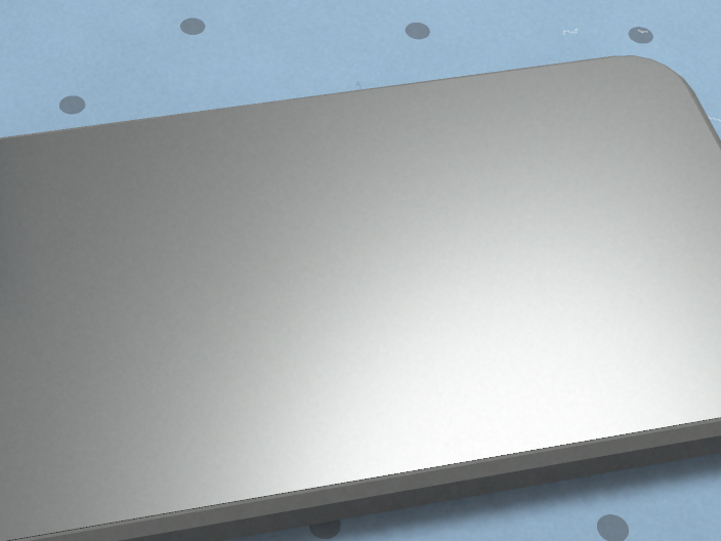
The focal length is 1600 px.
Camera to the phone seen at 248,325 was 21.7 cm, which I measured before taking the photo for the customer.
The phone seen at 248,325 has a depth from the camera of 21.7 cm.
